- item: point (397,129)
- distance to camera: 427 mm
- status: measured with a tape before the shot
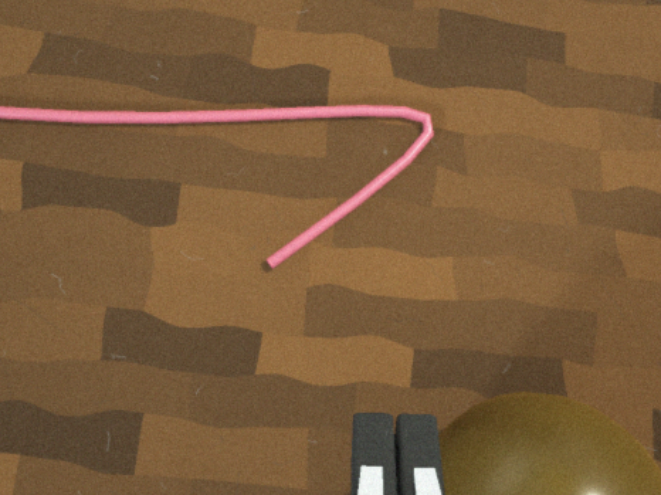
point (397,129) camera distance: 427 mm.
